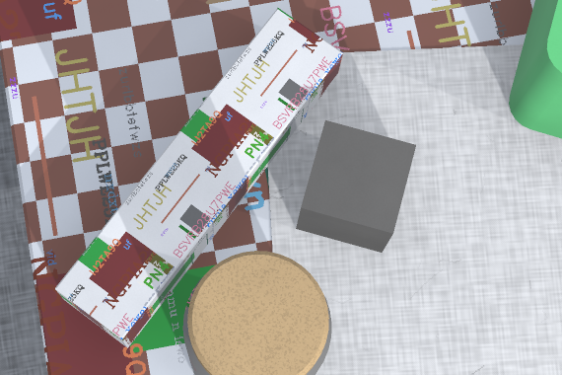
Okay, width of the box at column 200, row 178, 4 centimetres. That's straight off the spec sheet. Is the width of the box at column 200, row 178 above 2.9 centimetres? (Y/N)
Y

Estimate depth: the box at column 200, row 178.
approx. 53.1 centimetres

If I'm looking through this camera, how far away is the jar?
approx. 43.3 centimetres

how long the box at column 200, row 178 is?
approx. 16.1 centimetres

